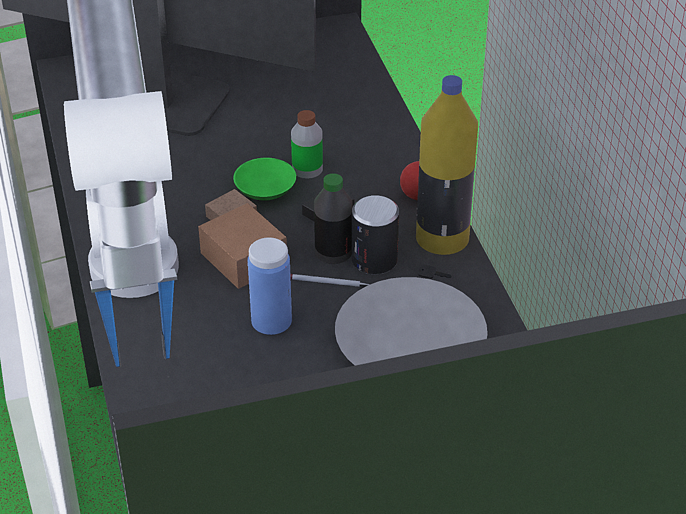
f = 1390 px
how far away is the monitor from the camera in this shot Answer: 243 centimetres
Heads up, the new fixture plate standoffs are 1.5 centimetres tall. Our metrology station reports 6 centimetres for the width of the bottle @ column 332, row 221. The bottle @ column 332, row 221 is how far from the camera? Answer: 223 centimetres
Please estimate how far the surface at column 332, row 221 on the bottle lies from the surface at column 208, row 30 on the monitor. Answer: 49 centimetres
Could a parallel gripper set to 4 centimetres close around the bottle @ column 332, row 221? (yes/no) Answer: no
